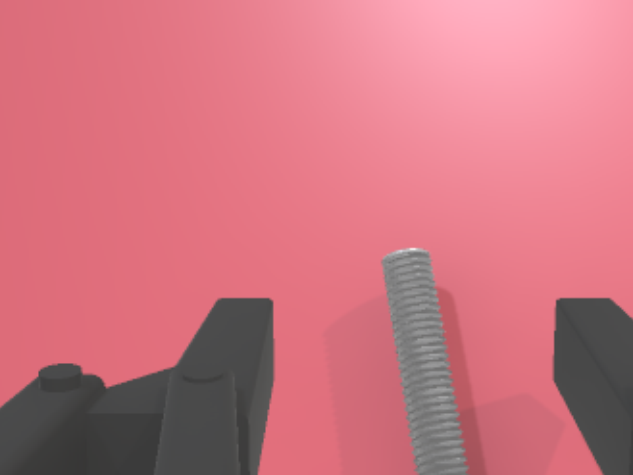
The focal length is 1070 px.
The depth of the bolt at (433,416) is 6 in.
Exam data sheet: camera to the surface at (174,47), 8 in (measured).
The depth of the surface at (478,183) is 7 in.
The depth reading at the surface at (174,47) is 8 in.
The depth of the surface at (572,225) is 6 in.
